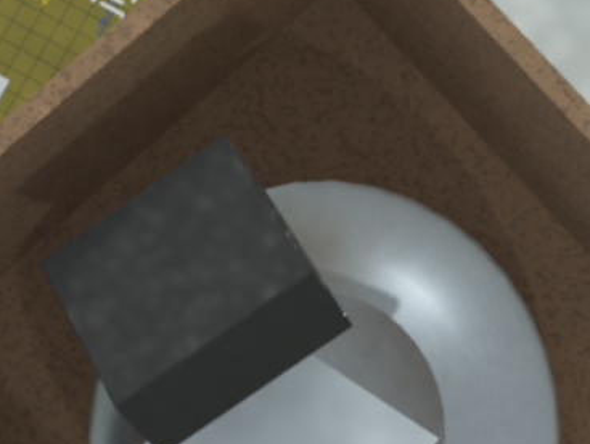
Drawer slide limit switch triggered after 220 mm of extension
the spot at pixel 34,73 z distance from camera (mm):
1060
